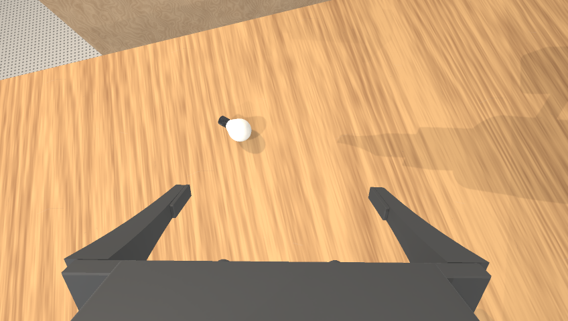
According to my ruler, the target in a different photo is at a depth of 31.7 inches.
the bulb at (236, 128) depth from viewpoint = 10.3 inches
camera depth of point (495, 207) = 9.9 inches
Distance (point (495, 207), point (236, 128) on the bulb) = 11.7 inches
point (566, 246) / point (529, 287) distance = 2.4 inches
